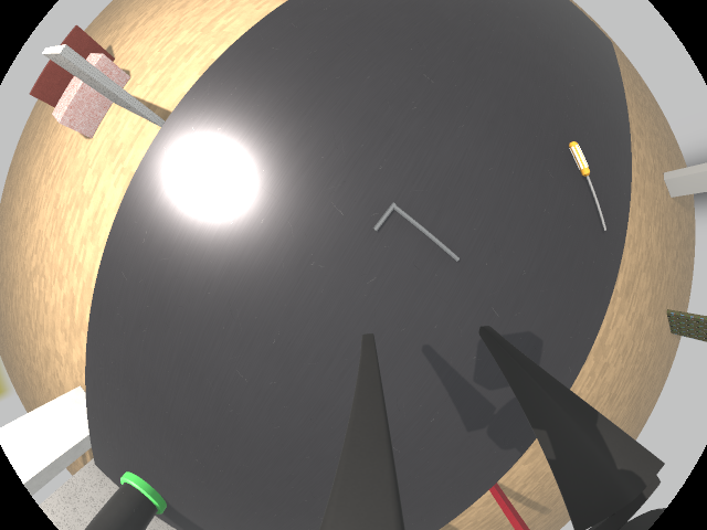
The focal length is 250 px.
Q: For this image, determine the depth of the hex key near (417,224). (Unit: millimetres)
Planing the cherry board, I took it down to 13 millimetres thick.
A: About 177 millimetres
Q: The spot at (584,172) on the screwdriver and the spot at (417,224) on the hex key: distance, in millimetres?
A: About 229 millimetres
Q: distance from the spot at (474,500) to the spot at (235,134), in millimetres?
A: About 504 millimetres
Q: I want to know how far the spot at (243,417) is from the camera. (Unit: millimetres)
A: About 178 millimetres
